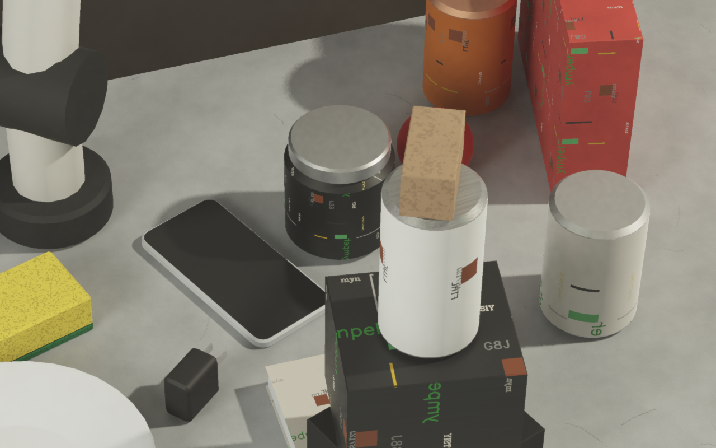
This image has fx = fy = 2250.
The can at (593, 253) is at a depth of 1.63m.
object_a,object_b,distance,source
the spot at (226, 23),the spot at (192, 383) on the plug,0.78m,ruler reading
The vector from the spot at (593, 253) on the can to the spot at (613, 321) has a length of 0.08m.
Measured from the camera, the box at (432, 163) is 1.37m away.
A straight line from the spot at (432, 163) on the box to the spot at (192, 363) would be 0.33m long.
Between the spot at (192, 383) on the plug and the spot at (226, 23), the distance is 0.78m.
